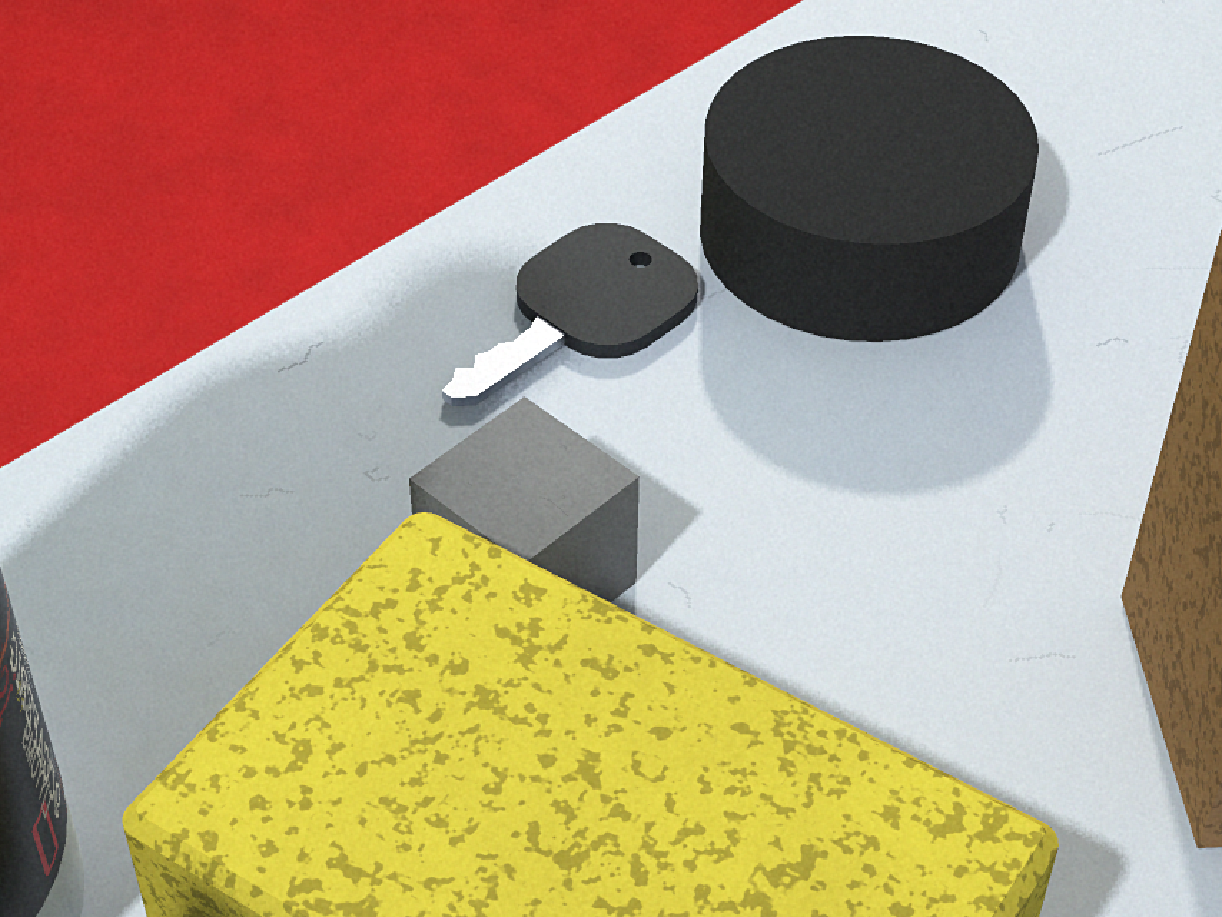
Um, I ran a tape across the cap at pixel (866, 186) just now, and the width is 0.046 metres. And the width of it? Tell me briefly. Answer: 0.046 metres wide.
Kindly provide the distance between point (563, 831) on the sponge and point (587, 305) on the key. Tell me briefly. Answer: 0.117 metres
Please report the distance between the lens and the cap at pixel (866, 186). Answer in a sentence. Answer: It's 0.321 metres away.
